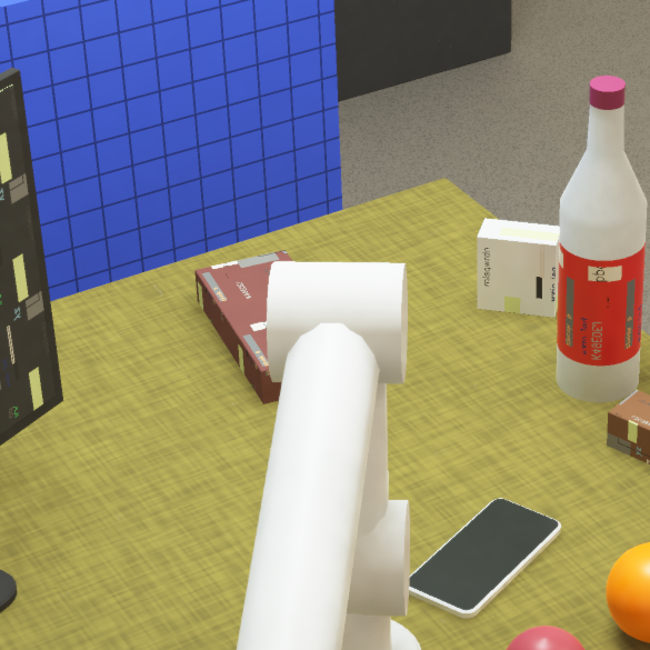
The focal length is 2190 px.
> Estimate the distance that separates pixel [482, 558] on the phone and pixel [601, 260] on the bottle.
Straight line: 29 cm.
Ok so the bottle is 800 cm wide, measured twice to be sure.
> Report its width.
I think there's been a mix-up: it looks like 7 cm, not 800 cm.
